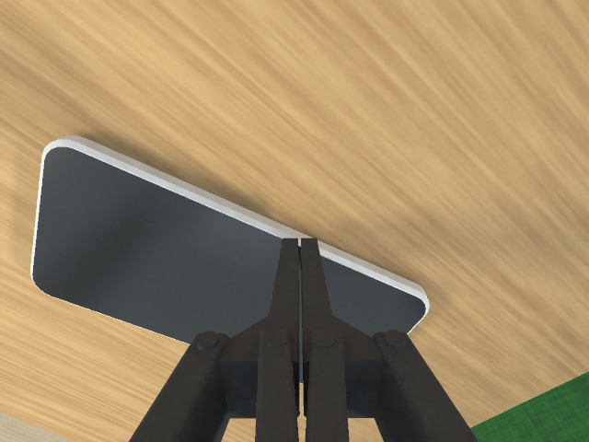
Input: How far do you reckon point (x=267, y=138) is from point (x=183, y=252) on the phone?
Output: Approximately 55 mm.
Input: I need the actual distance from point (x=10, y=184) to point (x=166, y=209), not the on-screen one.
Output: Approximately 63 mm.
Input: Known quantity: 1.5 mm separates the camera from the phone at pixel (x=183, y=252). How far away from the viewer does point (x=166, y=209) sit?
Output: Approximately 118 mm.
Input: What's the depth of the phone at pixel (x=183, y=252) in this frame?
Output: 1.5 mm can't be right. It looks like about 127 mm.
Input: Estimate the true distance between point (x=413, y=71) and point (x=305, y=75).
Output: Approximately 33 mm.
